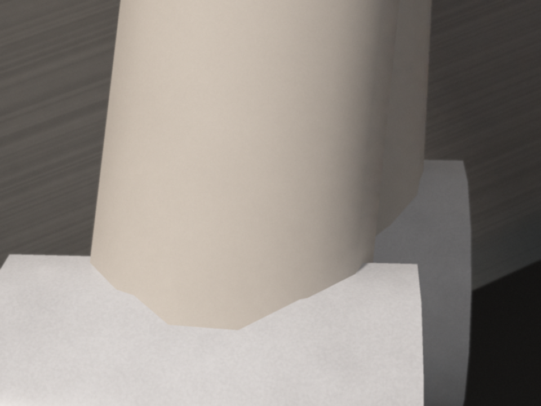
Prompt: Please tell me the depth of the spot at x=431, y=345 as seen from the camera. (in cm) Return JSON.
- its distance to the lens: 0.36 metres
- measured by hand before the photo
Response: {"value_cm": 36}

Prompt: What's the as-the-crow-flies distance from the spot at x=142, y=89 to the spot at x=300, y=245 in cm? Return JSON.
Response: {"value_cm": 4.5}

